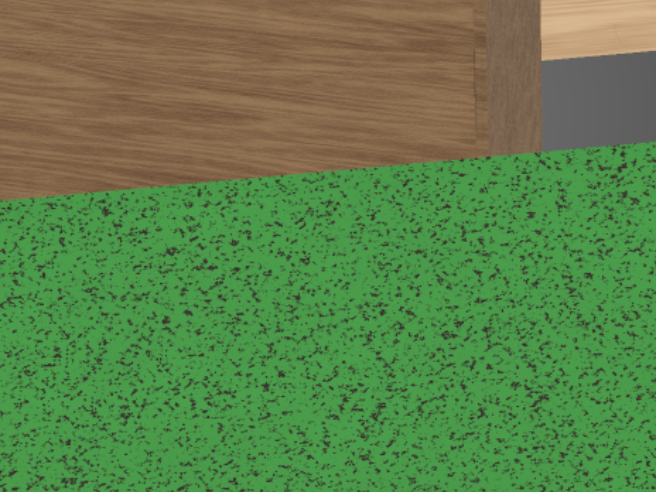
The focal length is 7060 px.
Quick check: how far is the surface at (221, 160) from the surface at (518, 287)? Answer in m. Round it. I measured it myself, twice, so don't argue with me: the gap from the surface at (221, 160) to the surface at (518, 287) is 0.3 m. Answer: 0.3 m
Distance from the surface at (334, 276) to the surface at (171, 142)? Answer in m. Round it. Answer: Approximately 0.3 m
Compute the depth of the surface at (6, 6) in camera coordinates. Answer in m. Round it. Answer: Approximately 4.3 m
